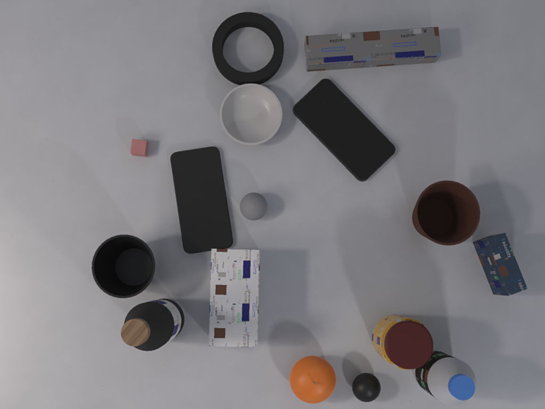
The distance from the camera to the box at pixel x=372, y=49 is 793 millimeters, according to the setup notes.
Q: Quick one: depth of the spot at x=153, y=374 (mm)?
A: About 785 millimeters.
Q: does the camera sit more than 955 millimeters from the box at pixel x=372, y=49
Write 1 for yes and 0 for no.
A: 0
